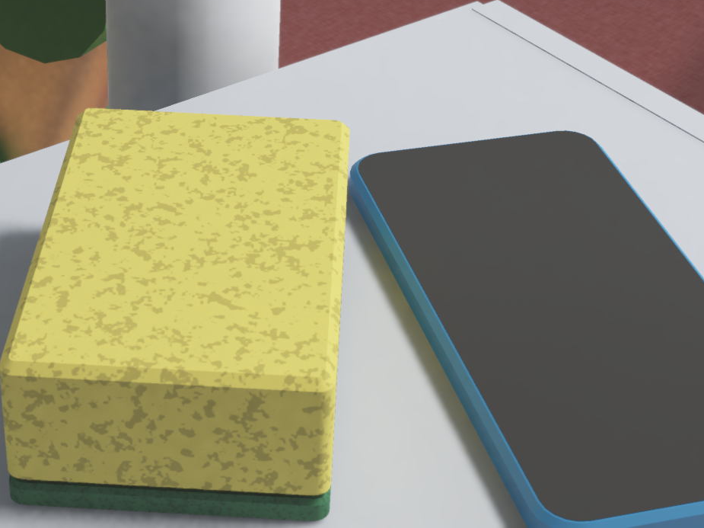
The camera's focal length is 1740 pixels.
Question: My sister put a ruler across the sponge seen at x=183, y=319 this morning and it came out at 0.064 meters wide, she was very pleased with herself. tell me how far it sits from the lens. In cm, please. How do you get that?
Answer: Physical size ≈ 6.4 cm (as stated)
Edge pixels: (18, 303), (339, 321)
Apparent size = √((339 − 18)² + (321 − 303)²) = 322 px
Distance = focal length × physical size ÷ apparent size = 1740 × 6.4 ÷ 322 = 34.6 cm
